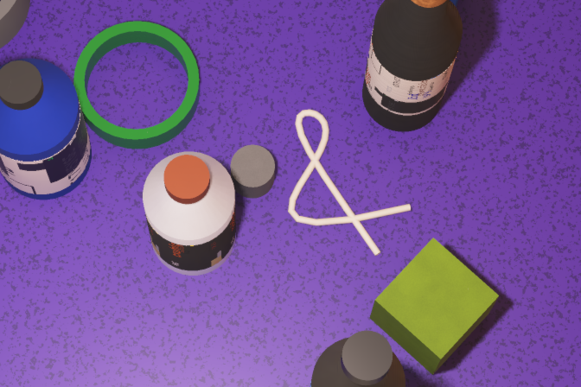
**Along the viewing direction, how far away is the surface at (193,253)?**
1.3 m

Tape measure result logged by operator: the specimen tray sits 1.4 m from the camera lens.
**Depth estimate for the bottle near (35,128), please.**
1.25 m

